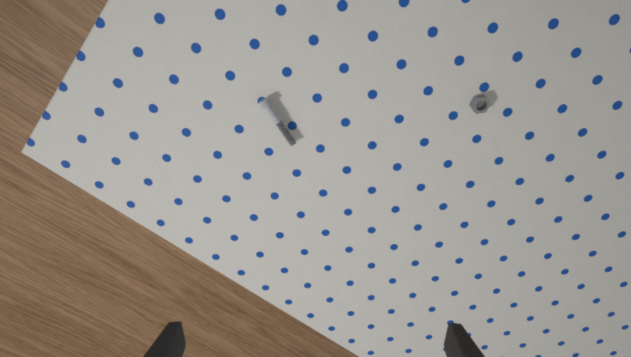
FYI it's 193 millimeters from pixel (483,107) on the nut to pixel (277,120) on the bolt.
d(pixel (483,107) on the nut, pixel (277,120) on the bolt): 193 millimeters.
